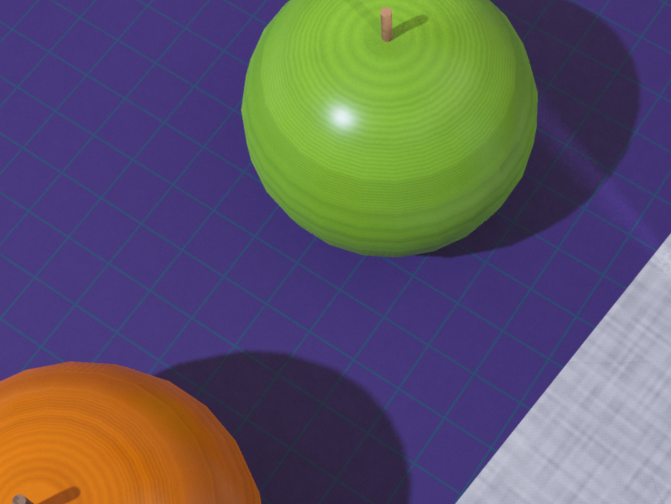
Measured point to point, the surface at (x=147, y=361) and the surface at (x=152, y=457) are 0.08 m apart.
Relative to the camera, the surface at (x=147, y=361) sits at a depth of 0.335 m.
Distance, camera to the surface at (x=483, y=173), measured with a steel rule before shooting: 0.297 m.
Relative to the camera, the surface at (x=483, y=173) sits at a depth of 0.297 m.
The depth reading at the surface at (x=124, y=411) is 0.262 m.
